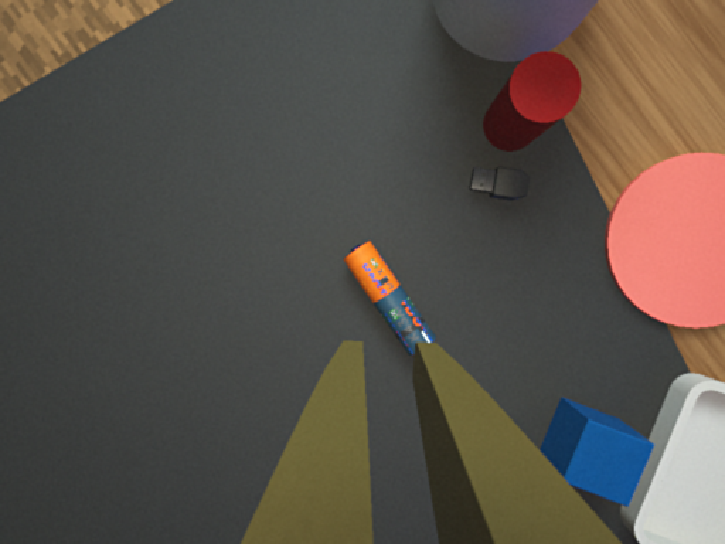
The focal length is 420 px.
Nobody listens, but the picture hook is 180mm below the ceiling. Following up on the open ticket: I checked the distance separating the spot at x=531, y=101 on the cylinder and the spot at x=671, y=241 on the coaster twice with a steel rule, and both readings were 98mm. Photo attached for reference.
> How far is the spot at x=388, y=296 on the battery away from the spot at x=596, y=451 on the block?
Approximately 104mm
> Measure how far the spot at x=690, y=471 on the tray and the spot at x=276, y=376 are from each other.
Approximately 197mm
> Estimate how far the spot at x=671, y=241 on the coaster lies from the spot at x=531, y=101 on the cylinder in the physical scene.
98mm
